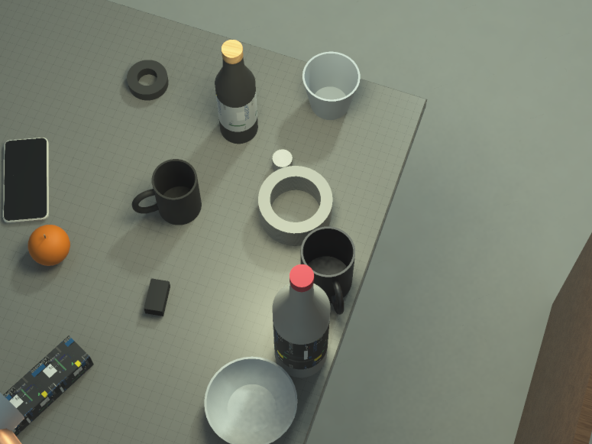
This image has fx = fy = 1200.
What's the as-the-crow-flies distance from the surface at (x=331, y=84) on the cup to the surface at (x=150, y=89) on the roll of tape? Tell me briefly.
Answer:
My estimate is 0.29 meters.
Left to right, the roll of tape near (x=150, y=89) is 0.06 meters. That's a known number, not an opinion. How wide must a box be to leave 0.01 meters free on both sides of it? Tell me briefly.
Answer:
It works out to 0.08 meters.
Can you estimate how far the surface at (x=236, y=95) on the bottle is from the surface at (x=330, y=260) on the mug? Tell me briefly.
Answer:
I get 0.27 meters.
